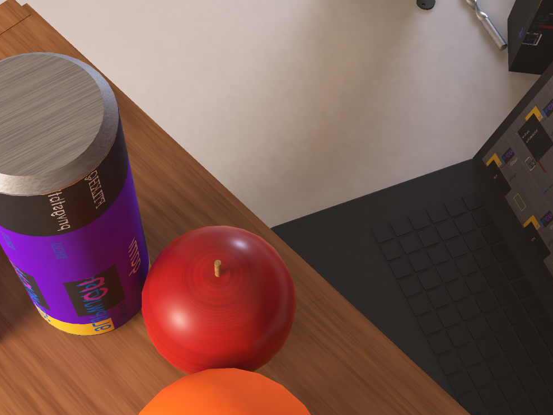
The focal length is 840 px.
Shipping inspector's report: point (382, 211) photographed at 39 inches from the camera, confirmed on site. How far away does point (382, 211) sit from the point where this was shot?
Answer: The z-distance from the camera to point (382, 211) is 39 inches.
